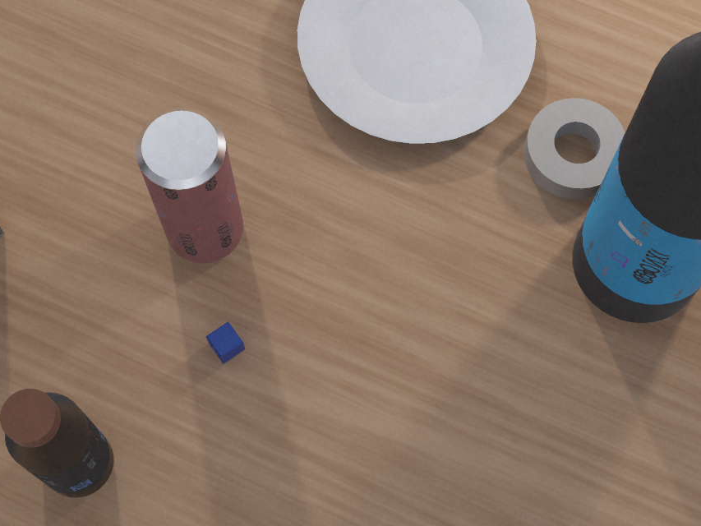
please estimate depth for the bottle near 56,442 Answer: approximately 27.1 inches
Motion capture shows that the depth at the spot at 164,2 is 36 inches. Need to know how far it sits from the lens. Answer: 36 inches
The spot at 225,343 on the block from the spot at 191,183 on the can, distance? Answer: approximately 5.2 inches
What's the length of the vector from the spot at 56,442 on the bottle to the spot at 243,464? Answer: approximately 5.7 inches
